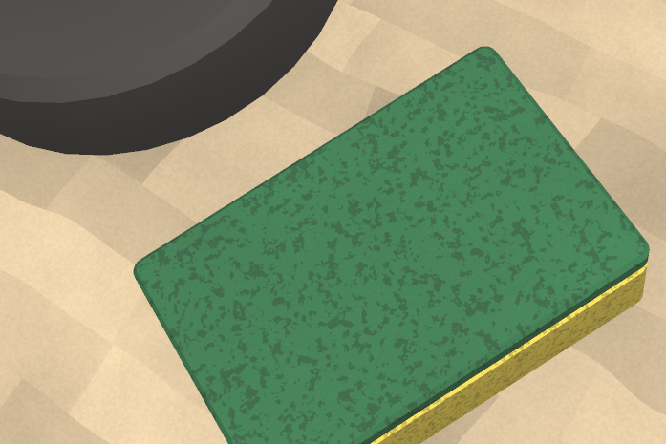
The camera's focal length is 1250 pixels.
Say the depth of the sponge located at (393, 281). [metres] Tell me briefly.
Depth: 0.24 metres.
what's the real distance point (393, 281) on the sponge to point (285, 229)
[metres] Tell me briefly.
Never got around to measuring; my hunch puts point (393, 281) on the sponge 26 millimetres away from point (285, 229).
Somewhere around 0.025 metres.
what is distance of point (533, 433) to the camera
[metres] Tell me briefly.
Estimated at 0.253 metres.
